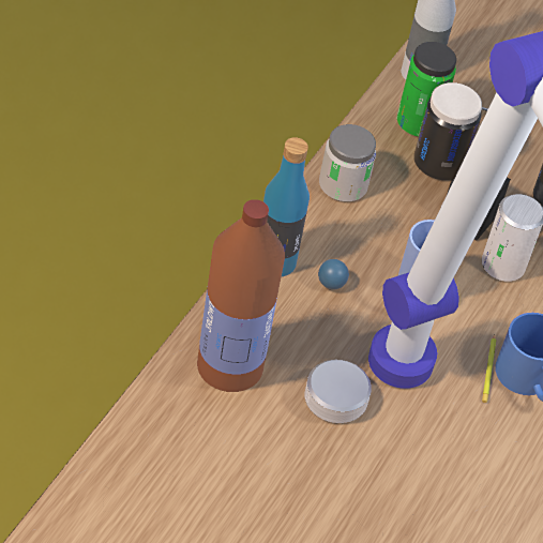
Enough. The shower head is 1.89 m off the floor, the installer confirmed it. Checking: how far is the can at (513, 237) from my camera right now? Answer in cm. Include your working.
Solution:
Physical span ≈ 13.0 cm
Edge pixels: (499, 279), (527, 196)
Span in the image = √((527 - 499)² + (279 - 196)²) = 88 px
Focal length ≈ 1650 px
Distance from the camera = focal length × physical span / span in the image = 1650 × 13.0 / 88 = 243.8 cm
